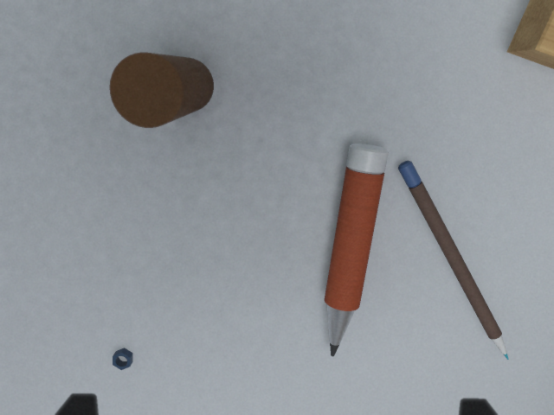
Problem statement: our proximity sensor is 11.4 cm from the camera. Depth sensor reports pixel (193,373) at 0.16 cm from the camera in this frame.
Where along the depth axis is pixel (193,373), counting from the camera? 0.16 cm can't be right. It looks like about 27.4 cm.
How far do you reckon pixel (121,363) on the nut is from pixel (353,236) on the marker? About 14.7 cm apart.
